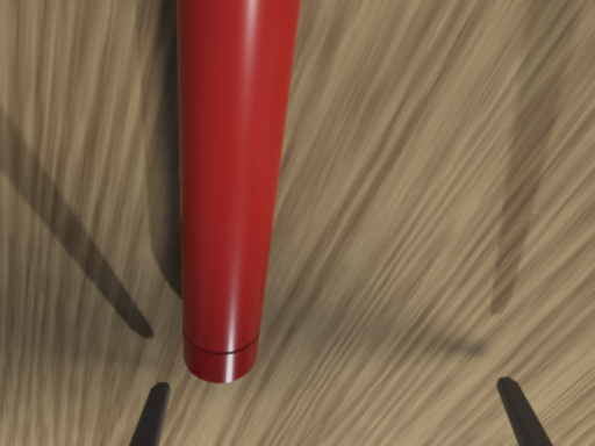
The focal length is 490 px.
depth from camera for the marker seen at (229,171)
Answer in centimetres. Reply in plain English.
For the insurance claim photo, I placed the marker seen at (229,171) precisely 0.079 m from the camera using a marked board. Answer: According to the information above, 7.9 cm.
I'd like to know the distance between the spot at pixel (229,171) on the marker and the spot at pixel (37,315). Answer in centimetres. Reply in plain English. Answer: It comes to 7.7 cm.
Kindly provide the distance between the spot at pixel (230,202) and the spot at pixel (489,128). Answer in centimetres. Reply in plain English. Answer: Straight line: 5.3 cm.
